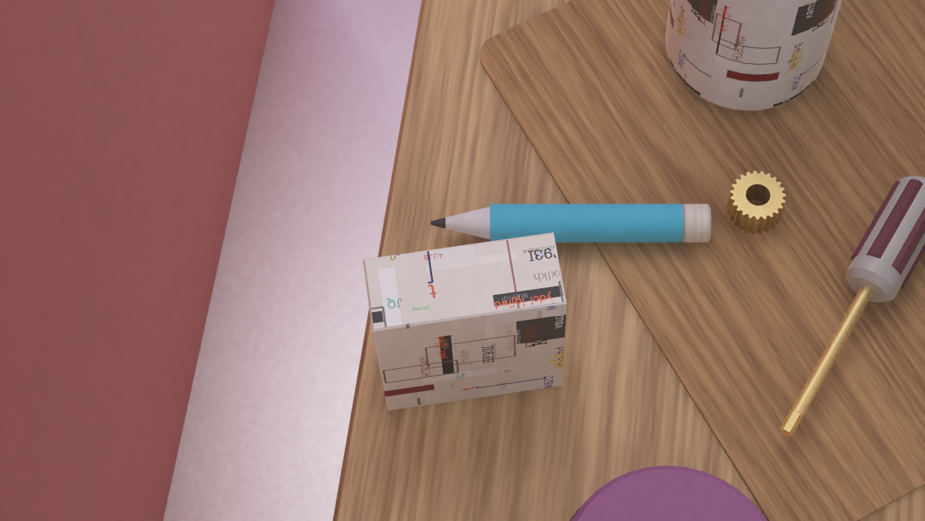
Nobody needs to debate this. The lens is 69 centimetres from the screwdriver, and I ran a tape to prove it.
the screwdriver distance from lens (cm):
69
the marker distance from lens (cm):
71.2
